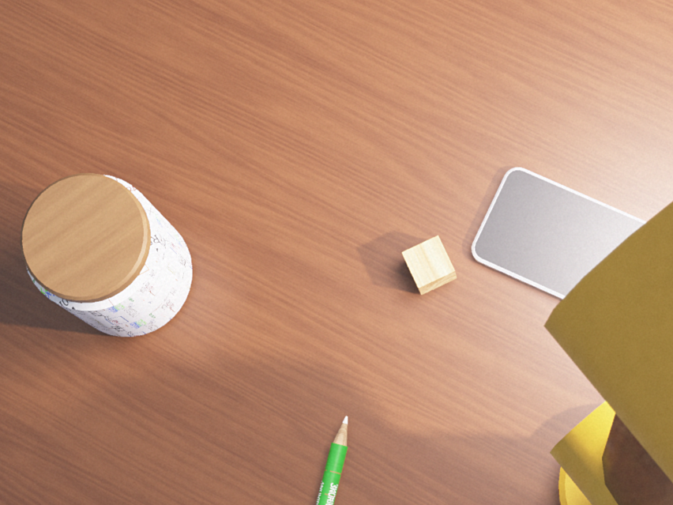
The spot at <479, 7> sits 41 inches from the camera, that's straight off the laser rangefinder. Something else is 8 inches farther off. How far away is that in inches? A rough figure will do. 49 inches
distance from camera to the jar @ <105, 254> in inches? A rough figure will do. 36 inches
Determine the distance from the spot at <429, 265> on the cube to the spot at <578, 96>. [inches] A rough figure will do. 5 inches
